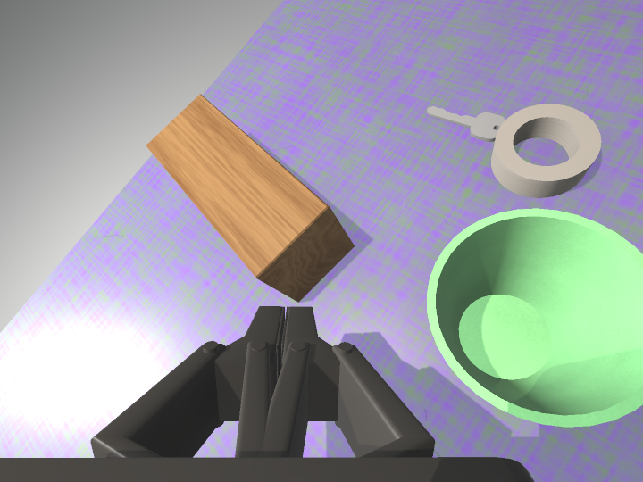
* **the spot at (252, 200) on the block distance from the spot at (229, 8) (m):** 1.811
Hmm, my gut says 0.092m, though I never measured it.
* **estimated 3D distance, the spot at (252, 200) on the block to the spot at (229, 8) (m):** 1.811
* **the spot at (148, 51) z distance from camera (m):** 1.696
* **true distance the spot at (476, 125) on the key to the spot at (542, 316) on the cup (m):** 0.124
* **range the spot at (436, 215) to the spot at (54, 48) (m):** 2.62
